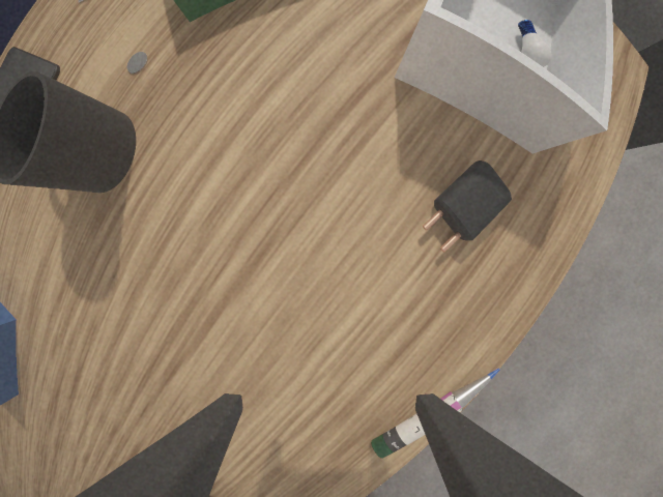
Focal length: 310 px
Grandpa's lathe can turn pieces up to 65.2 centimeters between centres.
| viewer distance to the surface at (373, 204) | 20.7 centimeters |
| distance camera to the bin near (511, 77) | 13.4 centimeters |
